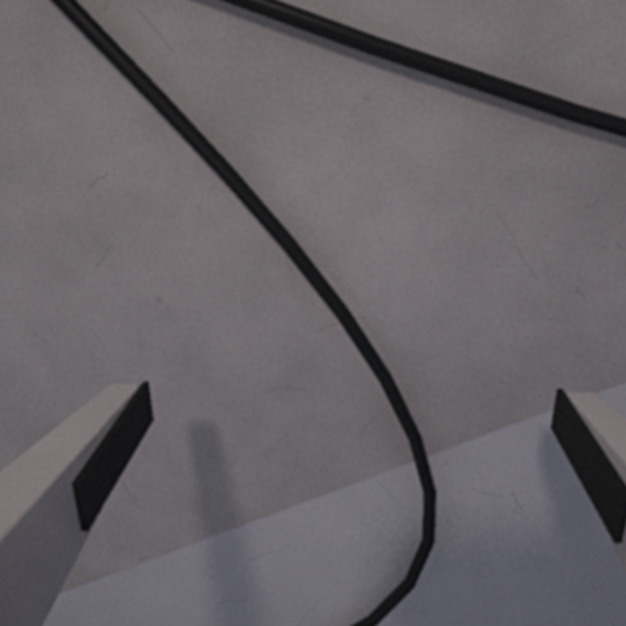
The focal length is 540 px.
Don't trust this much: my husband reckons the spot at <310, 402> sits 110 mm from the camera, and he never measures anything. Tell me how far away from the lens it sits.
167 mm
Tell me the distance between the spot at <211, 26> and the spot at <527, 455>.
152 mm
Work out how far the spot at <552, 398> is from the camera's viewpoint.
160 mm
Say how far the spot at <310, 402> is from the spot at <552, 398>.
73 mm
